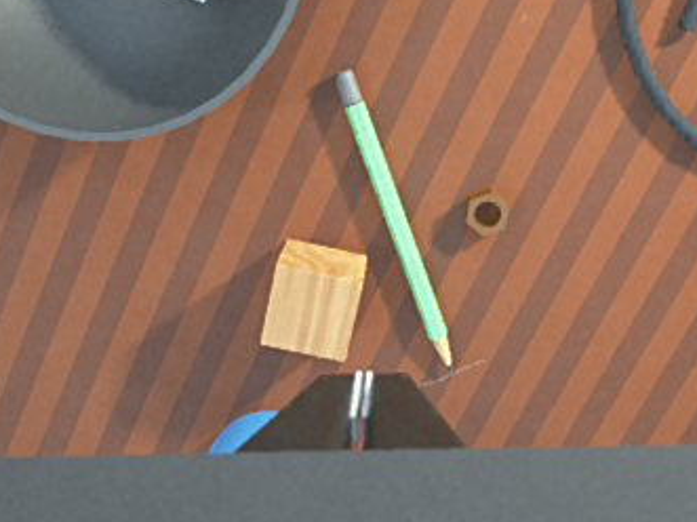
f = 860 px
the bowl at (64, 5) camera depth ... 12.8 inches
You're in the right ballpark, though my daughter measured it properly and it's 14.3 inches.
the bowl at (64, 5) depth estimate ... 14.3 inches
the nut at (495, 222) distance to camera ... 15 inches
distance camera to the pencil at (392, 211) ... 15 inches
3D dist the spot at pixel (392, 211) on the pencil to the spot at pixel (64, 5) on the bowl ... 6.5 inches
